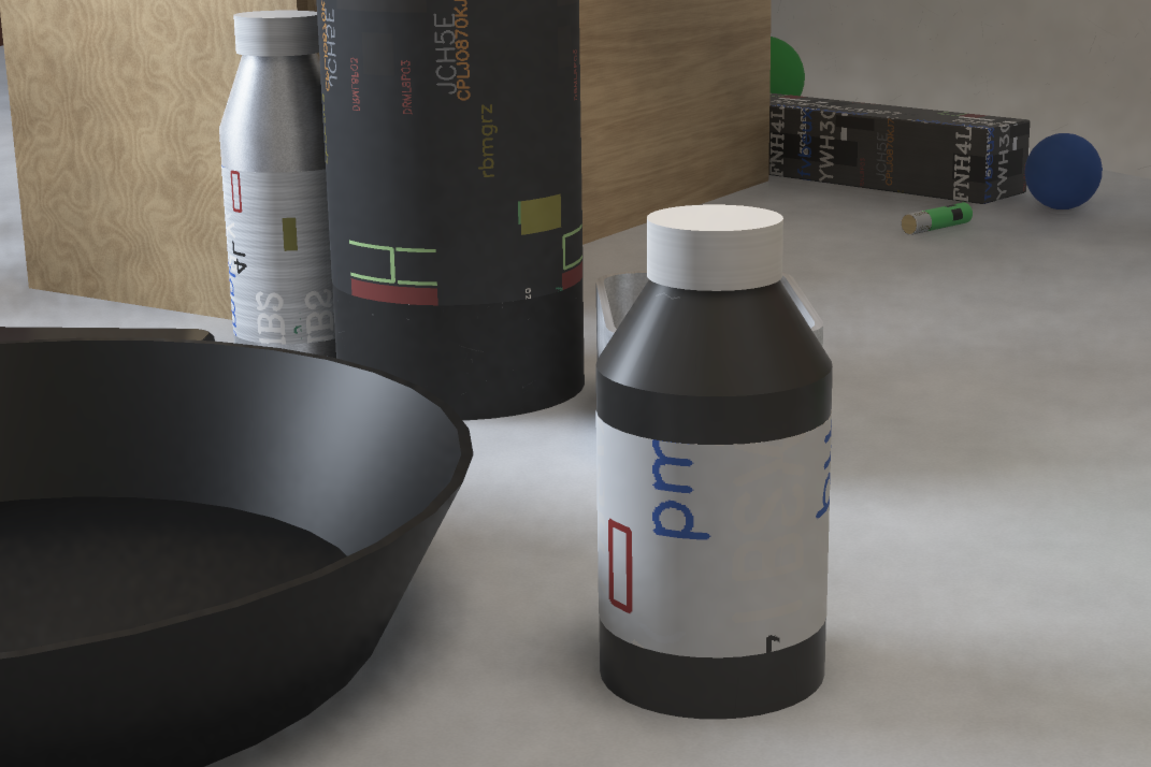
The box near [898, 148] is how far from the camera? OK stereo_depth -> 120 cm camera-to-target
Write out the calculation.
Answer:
Depth ≈ 120.0 cm (your figure)
No estimate is needed, so the answer is 120.0 cm.
